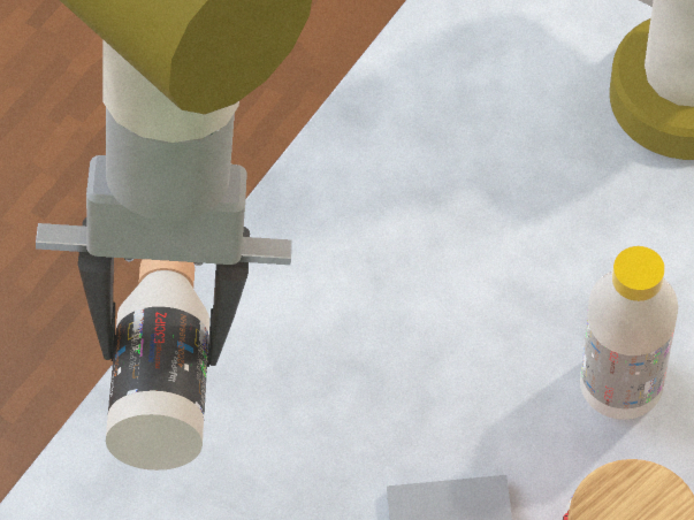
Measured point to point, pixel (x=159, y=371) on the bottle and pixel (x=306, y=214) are 33.6 centimeters apart.
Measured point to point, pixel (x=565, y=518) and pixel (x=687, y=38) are 35.3 centimeters apart.
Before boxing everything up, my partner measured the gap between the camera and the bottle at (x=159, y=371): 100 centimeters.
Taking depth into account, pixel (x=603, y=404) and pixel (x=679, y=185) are 17.7 centimeters apart.
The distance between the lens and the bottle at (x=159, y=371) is 100 centimeters.
